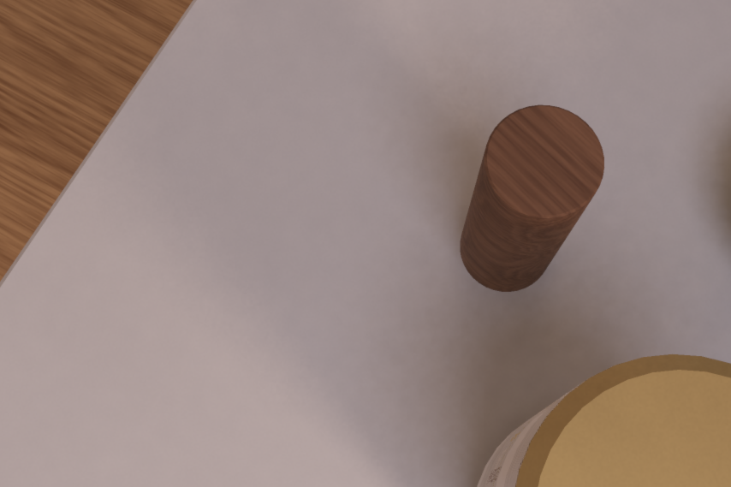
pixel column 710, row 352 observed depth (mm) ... 335
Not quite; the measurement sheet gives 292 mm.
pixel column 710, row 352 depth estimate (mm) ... 292
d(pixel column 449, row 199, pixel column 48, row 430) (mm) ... 130
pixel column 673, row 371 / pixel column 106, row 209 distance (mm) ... 176
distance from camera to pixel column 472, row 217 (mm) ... 261
